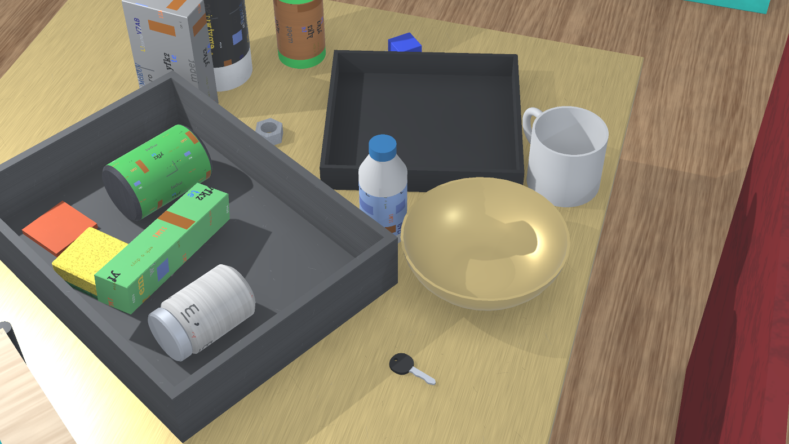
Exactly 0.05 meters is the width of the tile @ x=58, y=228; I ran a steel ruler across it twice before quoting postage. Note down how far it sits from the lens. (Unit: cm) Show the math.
True size = 5.0 cm, as given
Edges: (38, 244), (81, 213)
Apparent size = sqrt((81 - 38)**2 + (244 - 213)**2) = 53 px
Focal length ~ 1140 px
Depth = focal length * true size / apparent size = 1140 * 5.0 / 53 = 107.5 cm
